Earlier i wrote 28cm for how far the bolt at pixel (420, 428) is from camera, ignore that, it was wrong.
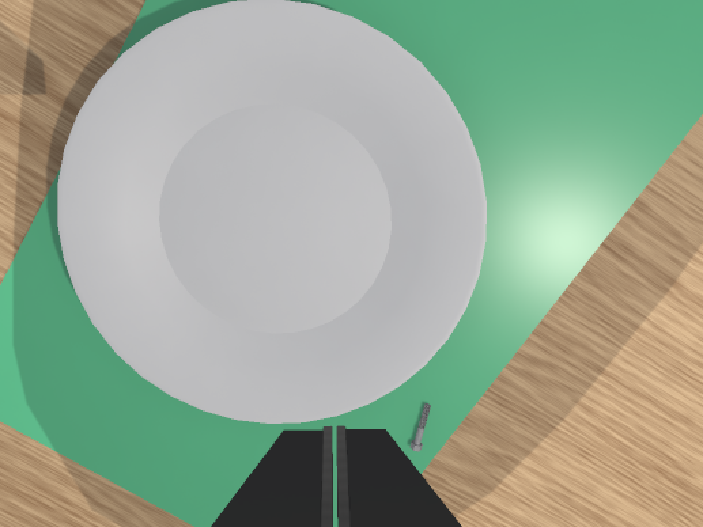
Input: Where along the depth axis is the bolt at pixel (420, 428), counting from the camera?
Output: 35.7cm
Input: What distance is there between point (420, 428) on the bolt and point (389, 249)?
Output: 11.3cm
